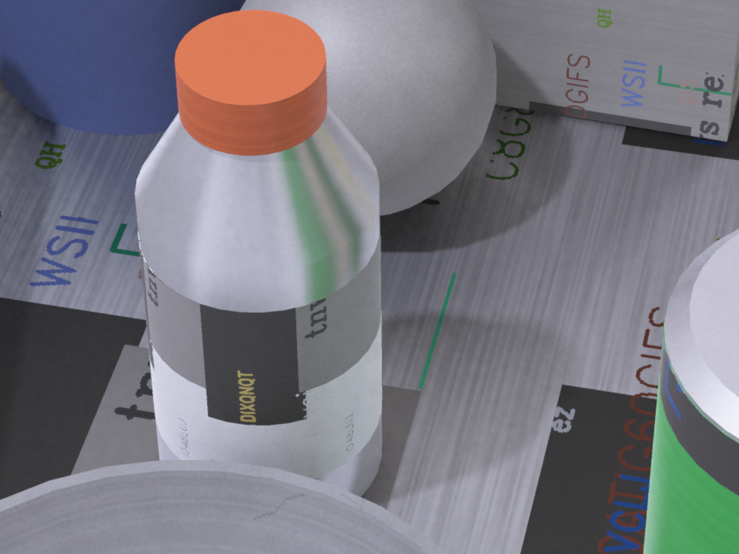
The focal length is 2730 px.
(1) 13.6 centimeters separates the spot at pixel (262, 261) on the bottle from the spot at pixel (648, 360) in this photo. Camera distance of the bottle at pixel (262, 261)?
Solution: approx. 57.8 centimeters
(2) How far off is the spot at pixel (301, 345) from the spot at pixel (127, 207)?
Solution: approx. 13.6 centimeters
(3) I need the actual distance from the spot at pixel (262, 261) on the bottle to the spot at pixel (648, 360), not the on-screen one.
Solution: 13.6 centimeters
